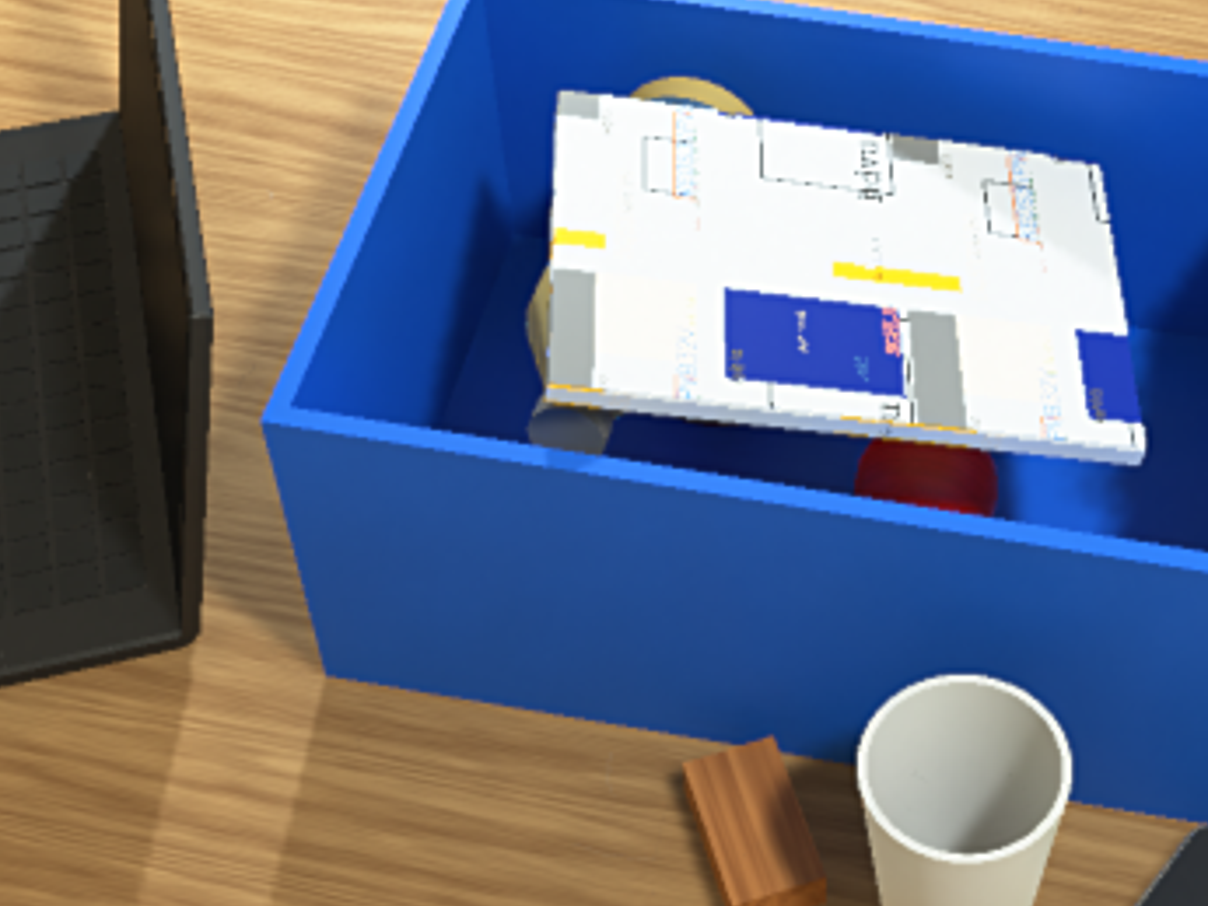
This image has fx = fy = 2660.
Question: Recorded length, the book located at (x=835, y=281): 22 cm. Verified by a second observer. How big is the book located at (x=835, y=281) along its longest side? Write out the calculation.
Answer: Physical span = 22.0 cm (from the question)
No estimate is needed, so the answer is 22.0 cm.
